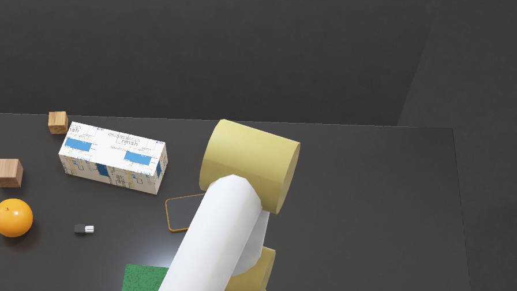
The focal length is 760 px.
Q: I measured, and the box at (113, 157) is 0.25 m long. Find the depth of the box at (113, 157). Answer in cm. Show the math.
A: Actual size = 25.0 cm (from the question)
Endpoints: (62, 145), (165, 169)
Size in the image = √((165 − 62)² + (169 − 145)²) = 106 px
Depth = focal length × actual size / size in the image = 760 × 25.0 / 106 = 179.2 cm
